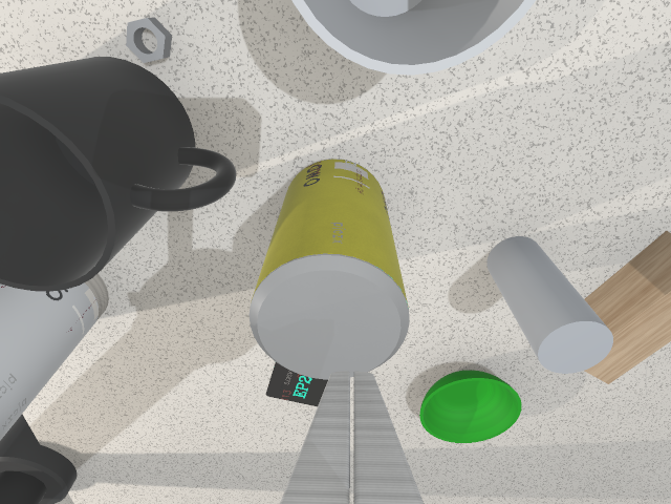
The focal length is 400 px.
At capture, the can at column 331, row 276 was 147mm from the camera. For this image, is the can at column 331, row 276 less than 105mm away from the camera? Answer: no
